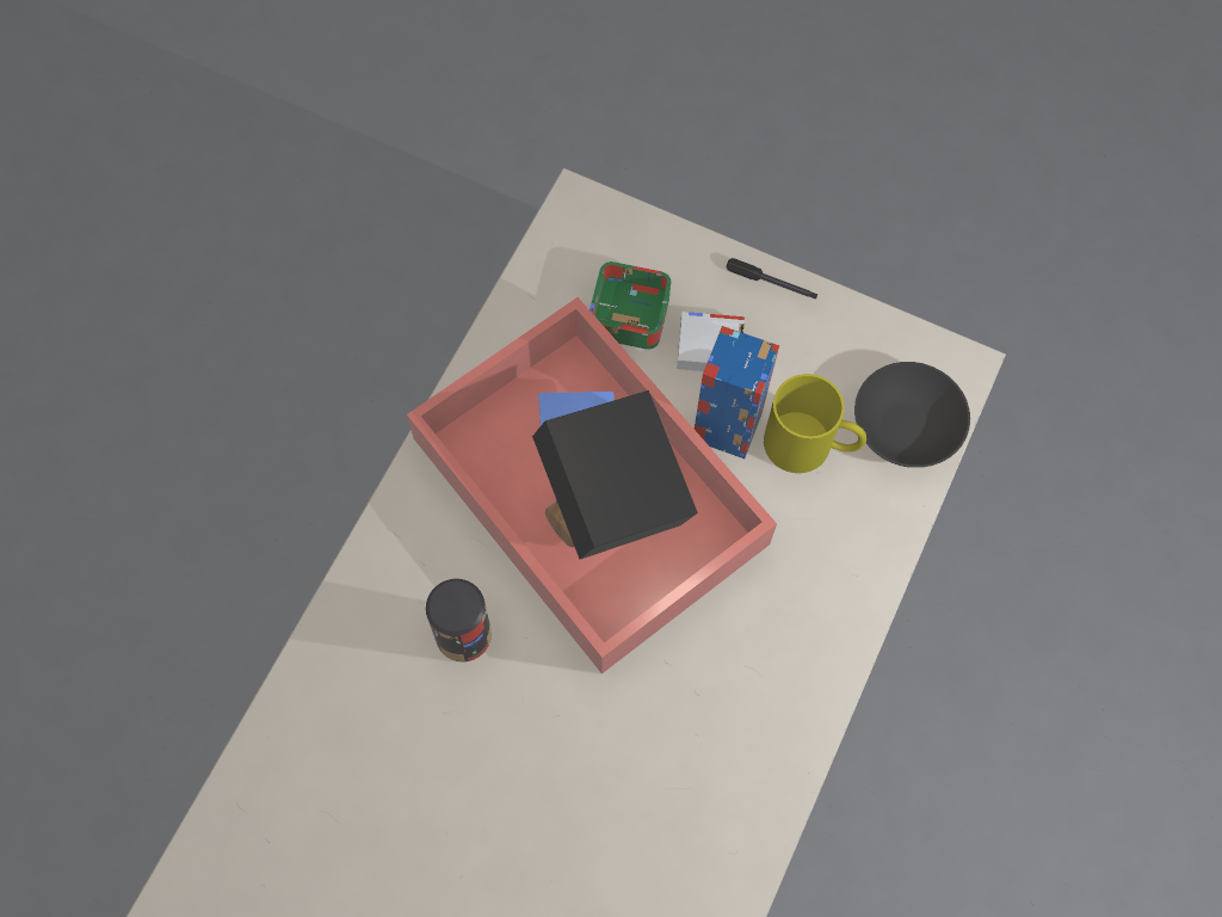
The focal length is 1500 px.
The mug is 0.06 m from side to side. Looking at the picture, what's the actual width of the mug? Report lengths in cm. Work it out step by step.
True size ≈ 6.0 cm (from the question)
No estimate is needed, so the answer is 6.0 cm.
